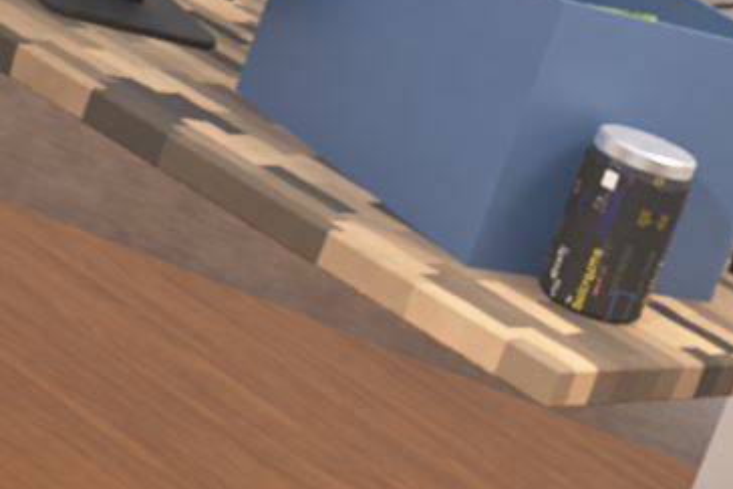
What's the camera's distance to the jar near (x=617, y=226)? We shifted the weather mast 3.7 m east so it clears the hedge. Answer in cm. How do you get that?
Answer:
True size ≈ 8.3 cm
Edges: (566, 206), (668, 245)
Size in pixels = √((668 − 566)² + (245 − 206)²) = 109 px
Focal length ≈ 2650 px
Depth = focal length × true size / size in pixels = 2650 × 8.3 / 109 = 201.8 cm
